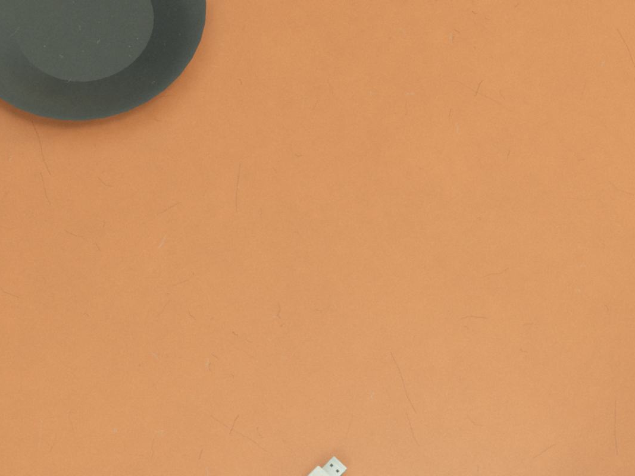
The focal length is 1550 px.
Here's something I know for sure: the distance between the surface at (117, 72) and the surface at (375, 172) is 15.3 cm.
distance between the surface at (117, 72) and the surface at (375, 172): 15.3 cm
